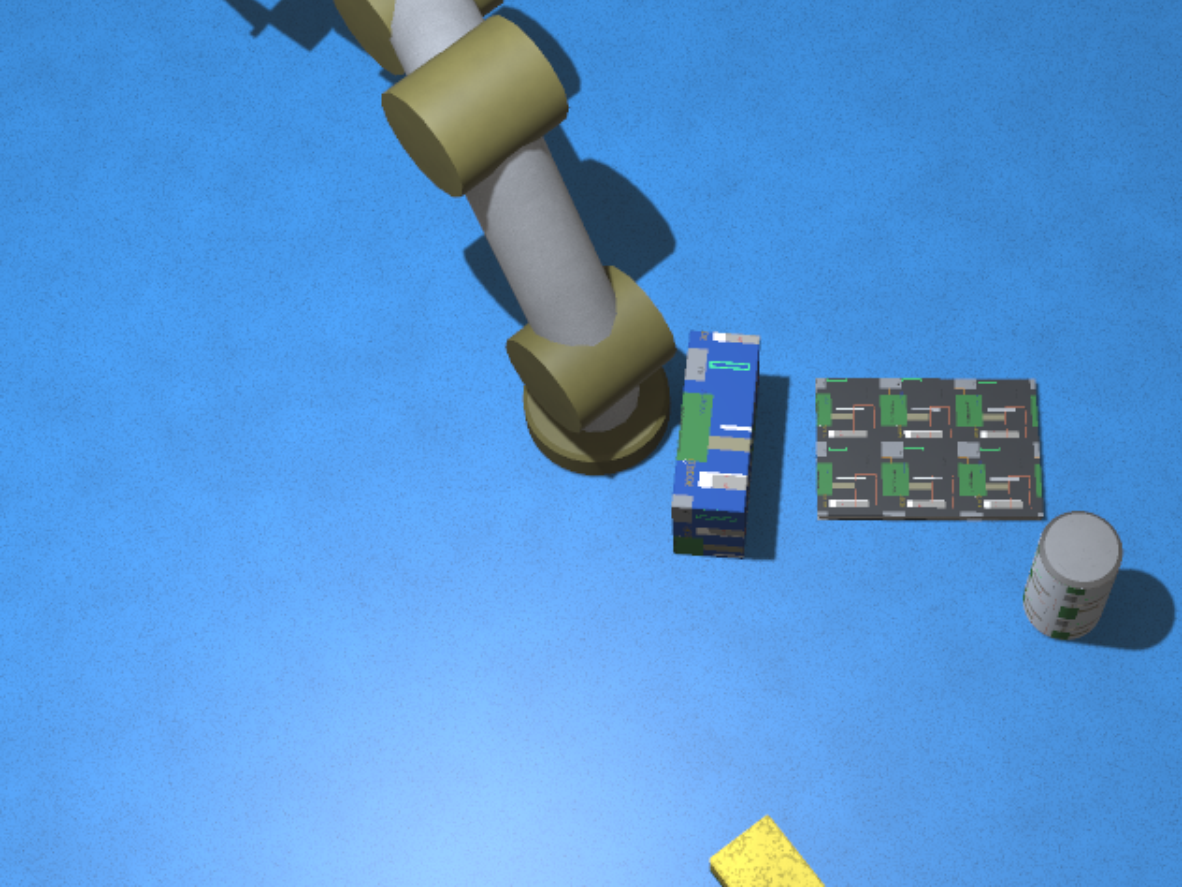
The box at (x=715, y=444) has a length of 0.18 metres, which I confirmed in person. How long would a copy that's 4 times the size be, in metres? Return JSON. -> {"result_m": 0.72}
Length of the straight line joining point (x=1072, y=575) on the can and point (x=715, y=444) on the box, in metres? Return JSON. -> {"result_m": 0.3}
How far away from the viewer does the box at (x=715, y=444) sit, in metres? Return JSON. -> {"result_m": 1.87}
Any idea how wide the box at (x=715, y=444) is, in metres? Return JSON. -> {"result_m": 0.06}
